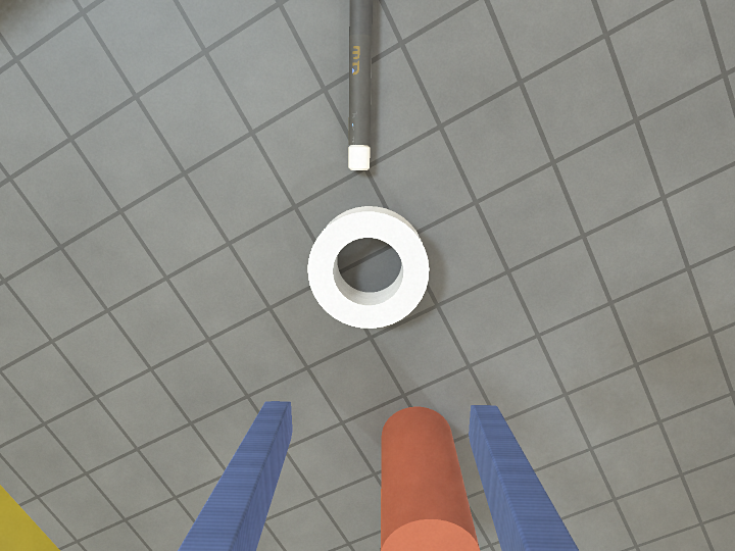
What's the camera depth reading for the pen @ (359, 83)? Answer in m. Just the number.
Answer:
0.18
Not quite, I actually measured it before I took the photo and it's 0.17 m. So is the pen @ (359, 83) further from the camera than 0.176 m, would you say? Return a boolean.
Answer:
False
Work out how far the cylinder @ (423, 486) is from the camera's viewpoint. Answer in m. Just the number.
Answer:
0.169
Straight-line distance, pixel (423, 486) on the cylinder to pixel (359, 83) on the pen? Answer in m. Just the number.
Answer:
0.161
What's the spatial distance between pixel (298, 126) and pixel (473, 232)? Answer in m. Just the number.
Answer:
0.09
